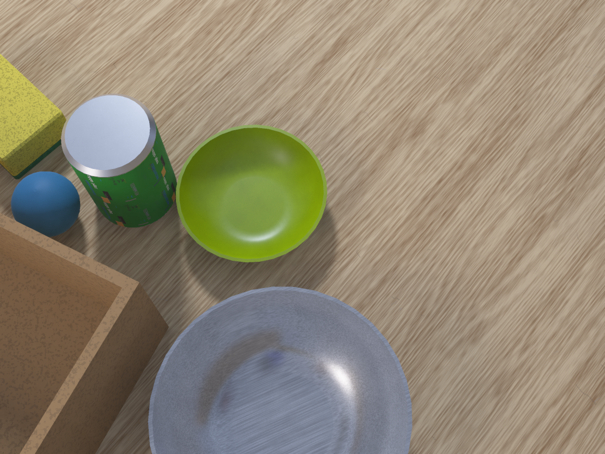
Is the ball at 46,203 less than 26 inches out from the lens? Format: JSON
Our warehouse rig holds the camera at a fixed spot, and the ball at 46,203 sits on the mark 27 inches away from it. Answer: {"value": false}
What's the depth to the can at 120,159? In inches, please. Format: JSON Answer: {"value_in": 24.9}
